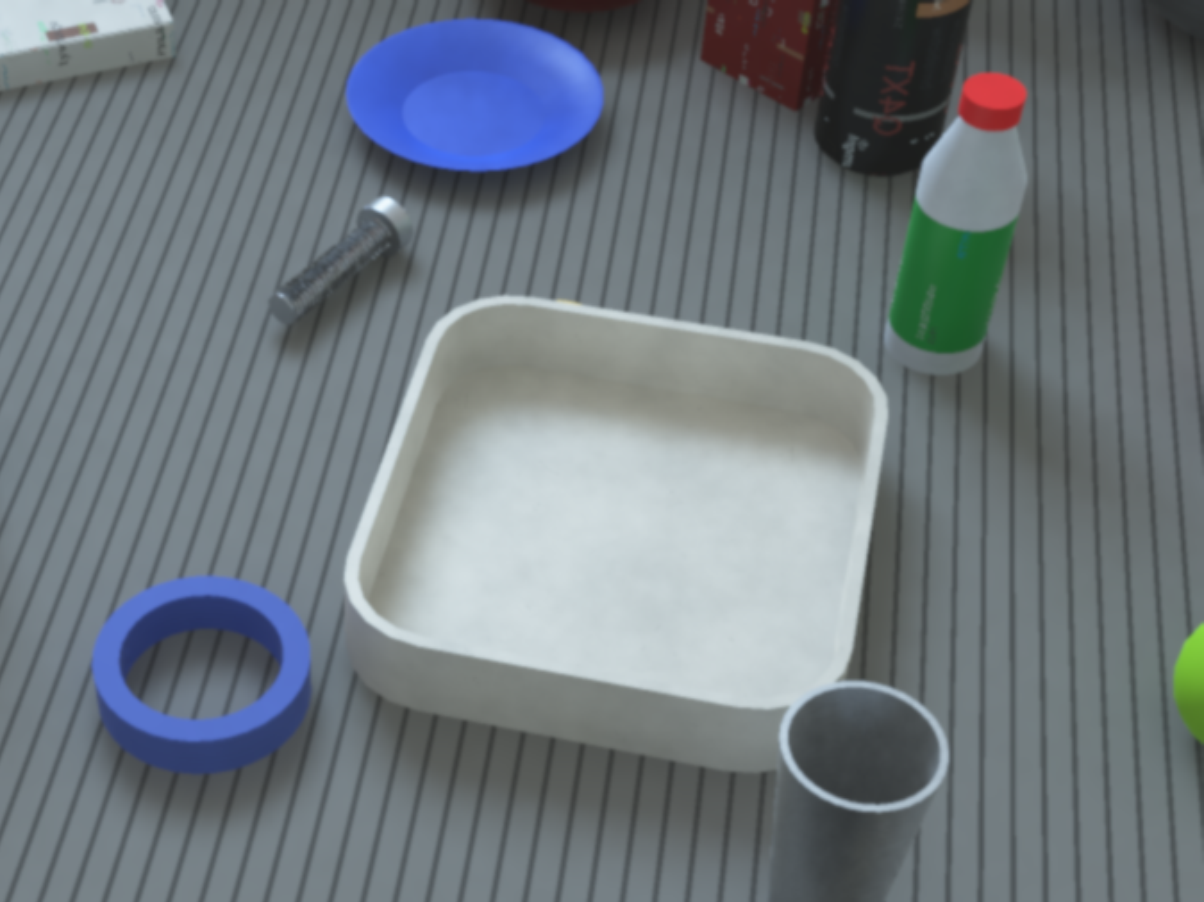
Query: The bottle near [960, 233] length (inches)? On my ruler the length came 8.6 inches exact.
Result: 8.6 inches
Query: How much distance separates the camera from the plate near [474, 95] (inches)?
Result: 69.9 inches
